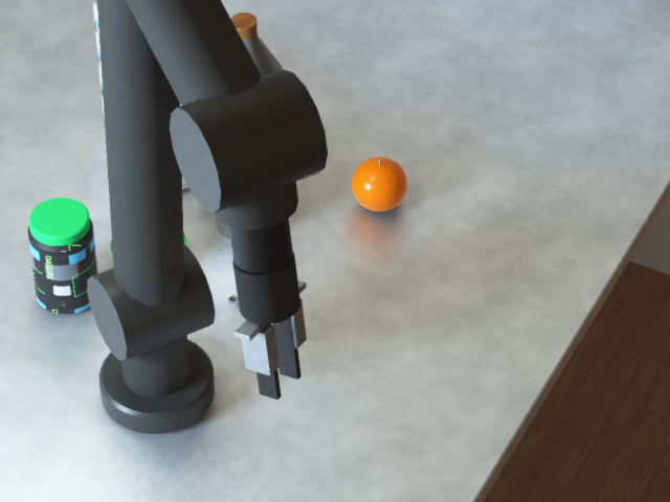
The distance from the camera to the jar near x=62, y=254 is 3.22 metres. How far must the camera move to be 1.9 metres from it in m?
1.32 metres
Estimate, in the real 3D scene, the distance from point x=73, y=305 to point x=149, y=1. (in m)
0.89 metres
